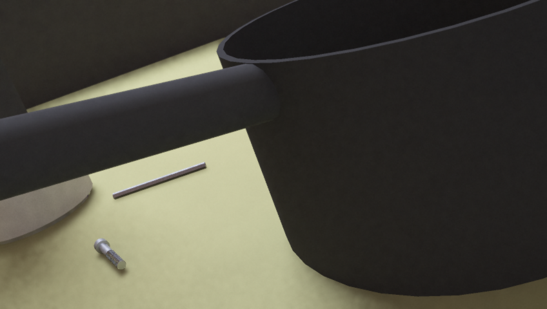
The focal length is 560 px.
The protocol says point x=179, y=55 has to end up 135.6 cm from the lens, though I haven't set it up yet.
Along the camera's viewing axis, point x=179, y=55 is 85 cm out.
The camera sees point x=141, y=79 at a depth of 76.1 cm.
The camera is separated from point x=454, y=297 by 19.8 cm.
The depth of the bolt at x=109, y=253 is 29.8 cm.
